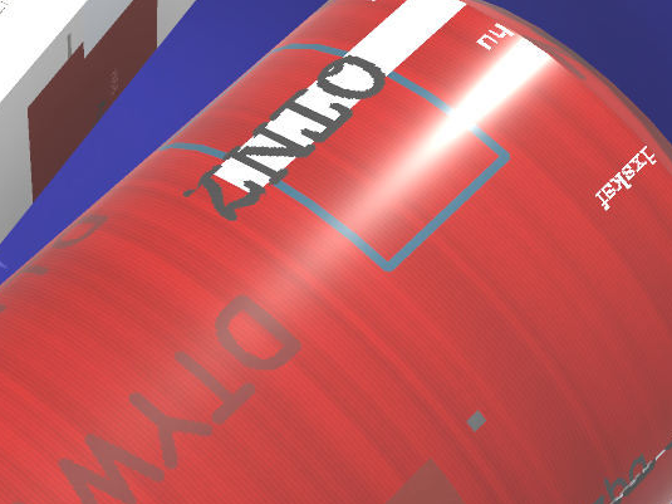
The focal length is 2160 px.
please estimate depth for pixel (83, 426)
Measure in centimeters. 24.6
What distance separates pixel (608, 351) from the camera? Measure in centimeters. 26.2
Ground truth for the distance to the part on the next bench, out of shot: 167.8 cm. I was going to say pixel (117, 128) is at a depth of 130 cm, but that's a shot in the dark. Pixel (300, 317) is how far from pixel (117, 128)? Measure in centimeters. 11.7
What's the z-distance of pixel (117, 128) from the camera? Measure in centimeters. 36.1
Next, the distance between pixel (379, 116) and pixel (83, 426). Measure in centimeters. 5.4
